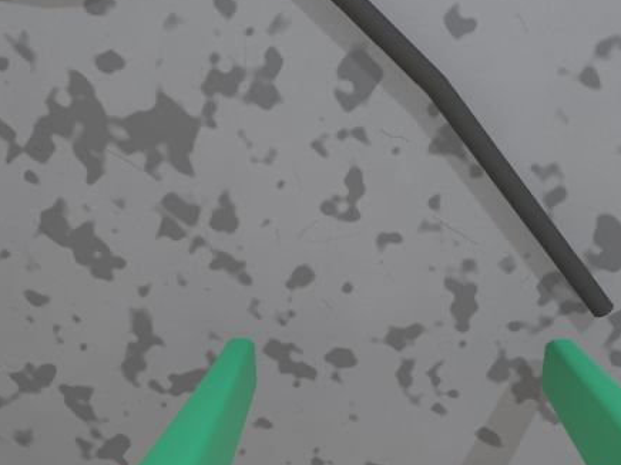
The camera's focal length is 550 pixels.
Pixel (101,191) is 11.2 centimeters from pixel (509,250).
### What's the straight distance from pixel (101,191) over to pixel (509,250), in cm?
Straight line: 11.2 centimeters.

